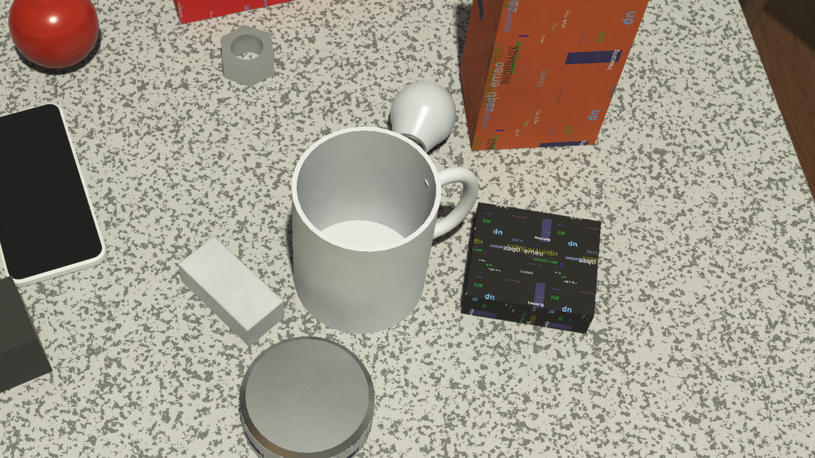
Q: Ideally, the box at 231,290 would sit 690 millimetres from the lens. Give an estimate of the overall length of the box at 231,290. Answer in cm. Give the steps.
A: Depth ≈ 75.2 cm
Edges: (193, 253), (270, 328)
Size in the image = √((270 - 193)² + (328 - 253)²) = 107 px
Focal length ≈ 1120 px
Actual size = depth · size in the image / focal length = 75.2 · 107 / 1120 = 7.2 cm
